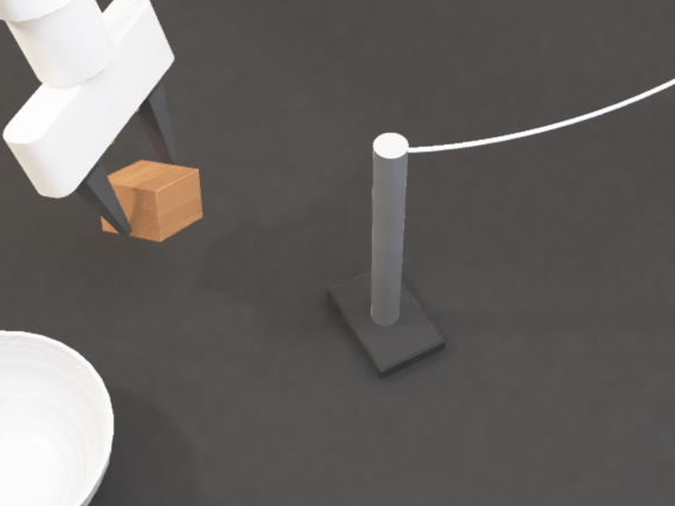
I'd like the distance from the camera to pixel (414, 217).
Around 93.9 centimeters

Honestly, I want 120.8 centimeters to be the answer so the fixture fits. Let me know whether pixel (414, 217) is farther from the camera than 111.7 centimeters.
Nope

